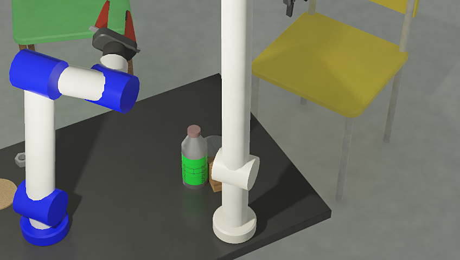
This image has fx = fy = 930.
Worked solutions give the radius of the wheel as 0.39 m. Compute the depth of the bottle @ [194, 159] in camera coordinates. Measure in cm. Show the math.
True span ≈ 5.9 cm
Endpoints: (181, 157), (207, 156)
Apparent span = √((207 - 181)² + (157 - 156)²) = 26 px
Distance from the camera = focal length × true span / apparent span = 930 × 5.9 / 26 = 211.0 cm
